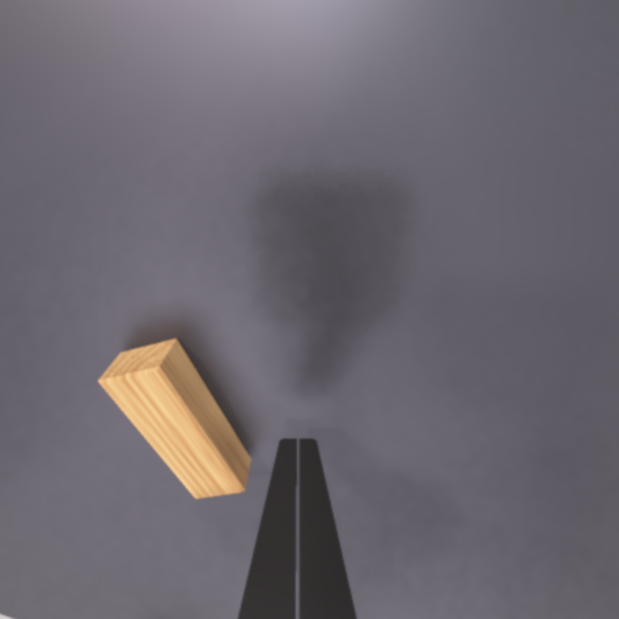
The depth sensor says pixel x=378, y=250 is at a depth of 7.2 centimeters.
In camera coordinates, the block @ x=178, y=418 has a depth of 8.2 centimeters.
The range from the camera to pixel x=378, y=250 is 7.2 centimeters.
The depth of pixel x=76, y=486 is 12 centimeters.
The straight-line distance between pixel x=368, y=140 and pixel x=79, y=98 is 5.2 centimeters.
